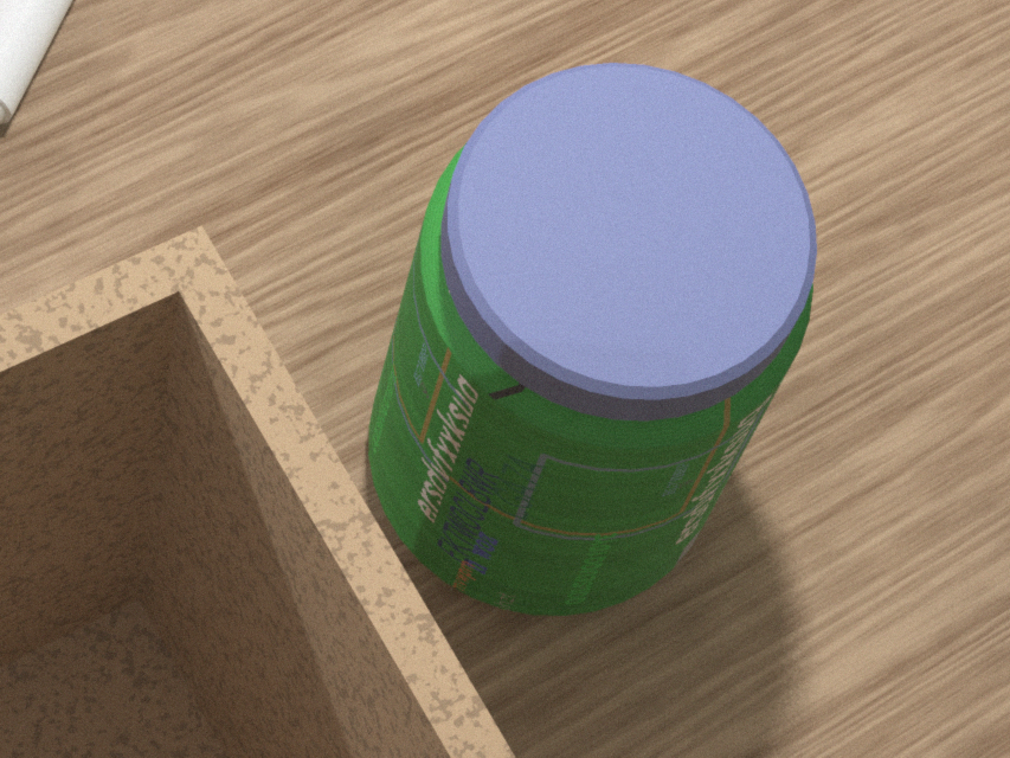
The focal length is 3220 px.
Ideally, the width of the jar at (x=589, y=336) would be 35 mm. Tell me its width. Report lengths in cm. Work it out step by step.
Depth ≈ 68.5 cm
Edge pixels: (416, 246), (754, 431)
Span in the image = √((754 − 416)² + (431 − 246)²) = 385 px
Physical span = depth × span in the image / focal length = 68.5 × 385 / 3220 = 8.2 cm
